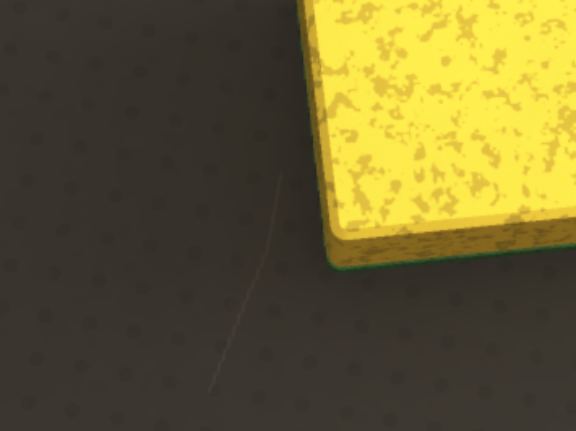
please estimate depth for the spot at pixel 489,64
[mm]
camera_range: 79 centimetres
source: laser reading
790 millimeters

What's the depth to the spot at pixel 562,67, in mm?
790 millimeters

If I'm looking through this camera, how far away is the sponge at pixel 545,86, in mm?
789 millimeters

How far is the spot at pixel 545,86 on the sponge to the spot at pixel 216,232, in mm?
113 millimeters

